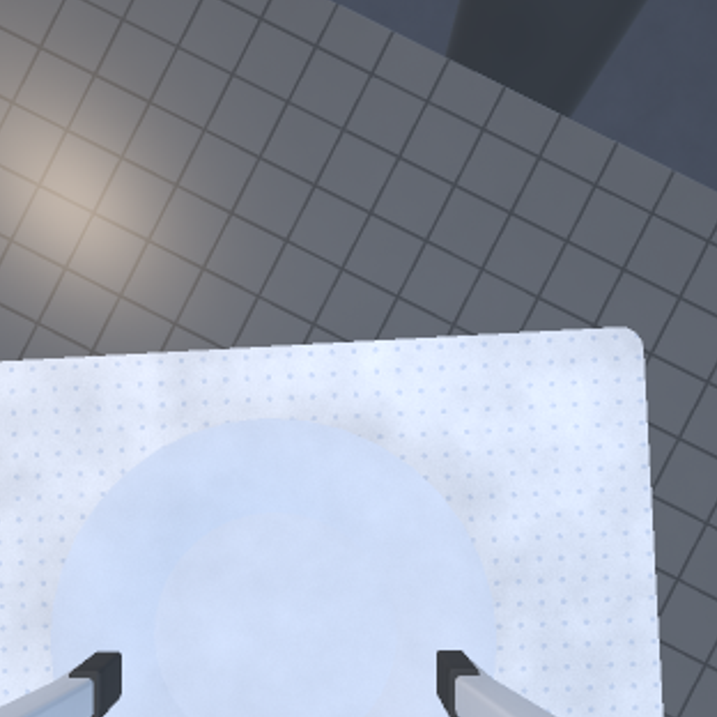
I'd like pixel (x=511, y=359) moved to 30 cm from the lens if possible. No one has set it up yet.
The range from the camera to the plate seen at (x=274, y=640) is 21 cm.
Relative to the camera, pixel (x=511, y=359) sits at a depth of 24 cm.
